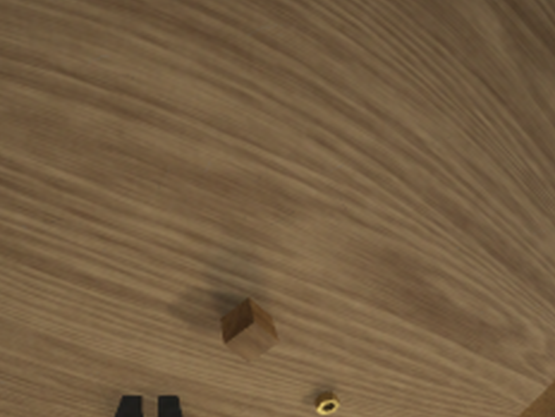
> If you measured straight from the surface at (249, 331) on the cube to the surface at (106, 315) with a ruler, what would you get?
That's roughly 10.1 centimetres.
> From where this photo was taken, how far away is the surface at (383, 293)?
Its depth is about 30.8 centimetres.
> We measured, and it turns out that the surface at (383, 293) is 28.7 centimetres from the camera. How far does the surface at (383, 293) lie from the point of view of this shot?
It's 28.7 centimetres away.
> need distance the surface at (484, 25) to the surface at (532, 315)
Straight line: 26.1 centimetres.
